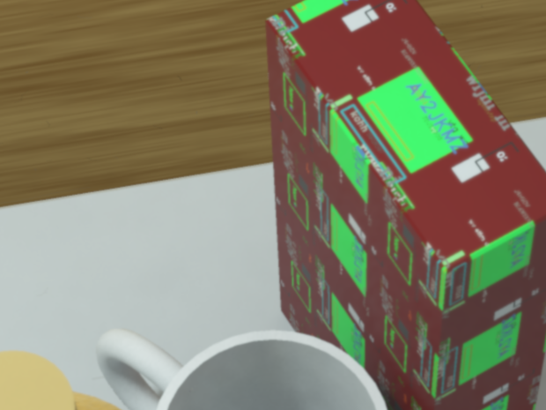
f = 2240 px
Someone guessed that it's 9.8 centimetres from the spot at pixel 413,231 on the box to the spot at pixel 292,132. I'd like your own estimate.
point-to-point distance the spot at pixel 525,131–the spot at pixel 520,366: 15.9 centimetres
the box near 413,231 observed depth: 56.8 centimetres
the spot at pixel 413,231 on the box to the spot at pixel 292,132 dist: 7.3 centimetres
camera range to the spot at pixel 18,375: 51.3 centimetres
